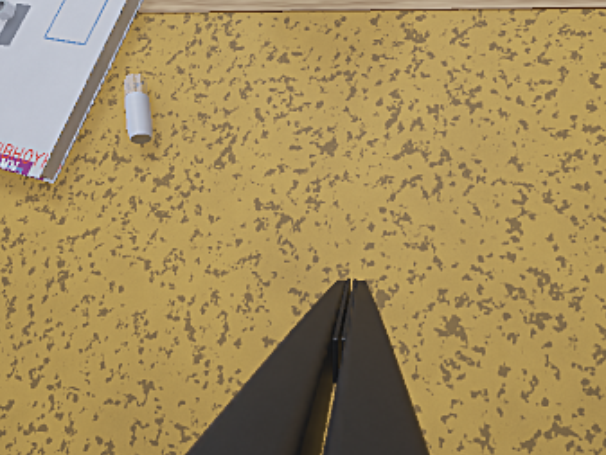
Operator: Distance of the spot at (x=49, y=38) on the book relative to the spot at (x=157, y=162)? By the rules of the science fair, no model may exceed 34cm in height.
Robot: 13cm.
